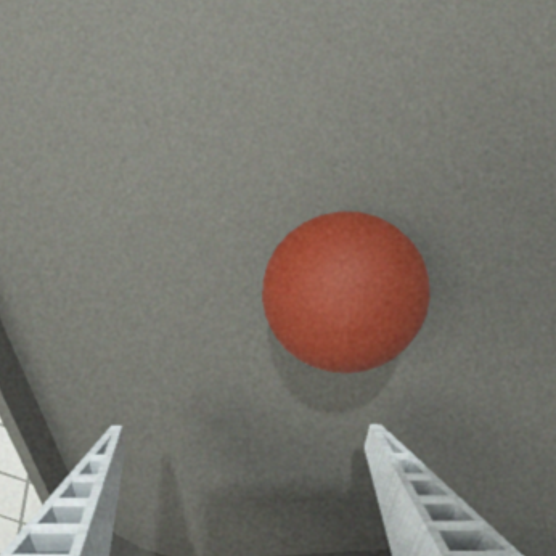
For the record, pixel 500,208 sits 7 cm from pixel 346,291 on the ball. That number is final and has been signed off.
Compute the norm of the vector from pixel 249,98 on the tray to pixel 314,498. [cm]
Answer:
15.9 centimetres
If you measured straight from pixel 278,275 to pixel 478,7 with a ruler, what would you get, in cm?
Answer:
9.1 centimetres
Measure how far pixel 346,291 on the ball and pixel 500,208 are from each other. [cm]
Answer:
7 centimetres
